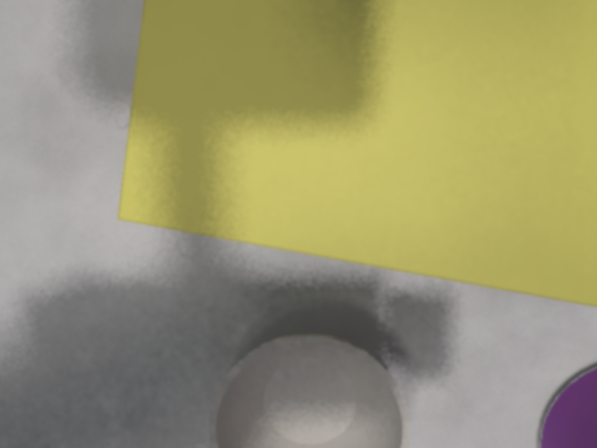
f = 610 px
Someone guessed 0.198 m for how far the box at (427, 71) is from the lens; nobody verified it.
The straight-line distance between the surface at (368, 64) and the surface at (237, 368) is 0.128 m.
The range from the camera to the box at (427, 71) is 0.169 m.
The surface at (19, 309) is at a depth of 0.268 m.
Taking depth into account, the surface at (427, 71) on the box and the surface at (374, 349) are 0.137 m apart.
